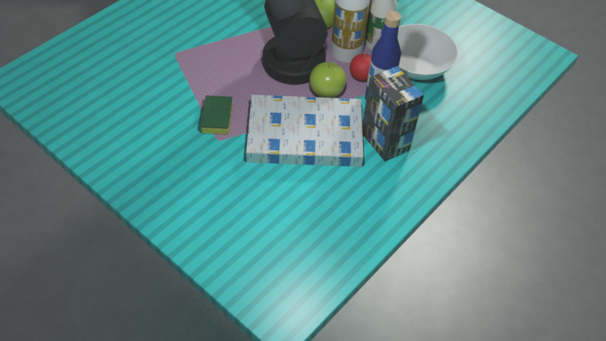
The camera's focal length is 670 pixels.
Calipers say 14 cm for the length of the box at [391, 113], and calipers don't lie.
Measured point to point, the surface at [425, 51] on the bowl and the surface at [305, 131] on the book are 29 cm apart.
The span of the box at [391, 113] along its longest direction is 14 cm.
